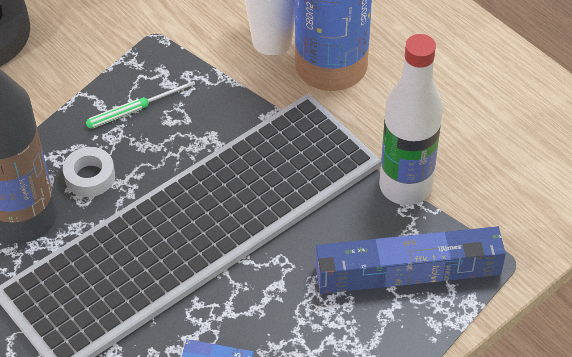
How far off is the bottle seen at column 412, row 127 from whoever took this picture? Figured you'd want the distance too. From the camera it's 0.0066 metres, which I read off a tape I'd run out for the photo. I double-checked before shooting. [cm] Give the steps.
0.0066 metres can't be right, so I'll go by the picture.
Actual span ≈ 5.8 cm
Edge pixels: (385, 117), (440, 121)
Span in the image = √((440 − 385)² + (121 − 117)²) = 55 px
Focal length ≈ 1370 px
Distance = focal length × actual span / span in the image = 1370 × 5.8 / 55 = 144.5 cm
